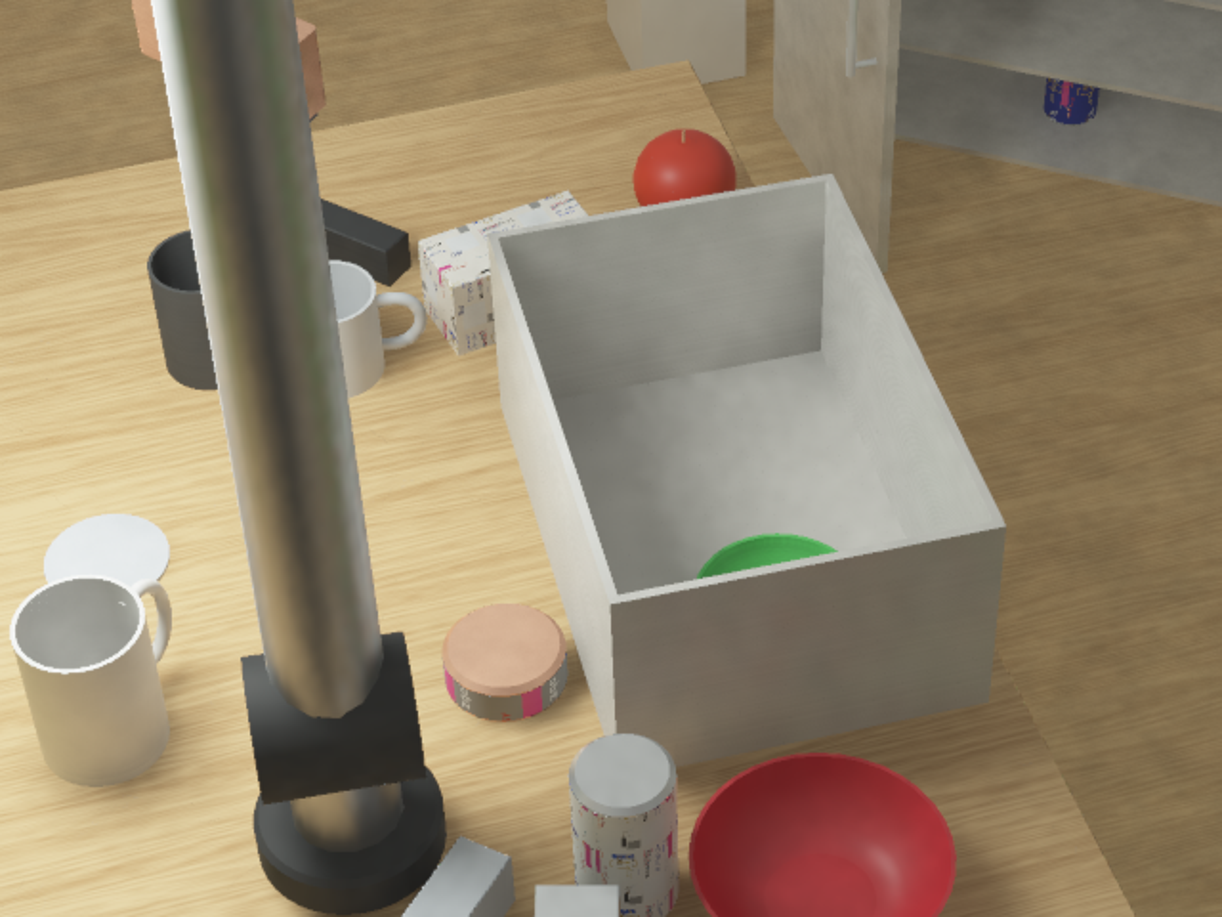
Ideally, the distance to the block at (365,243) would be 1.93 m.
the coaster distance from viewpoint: 1.96 m
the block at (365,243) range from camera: 2.15 m
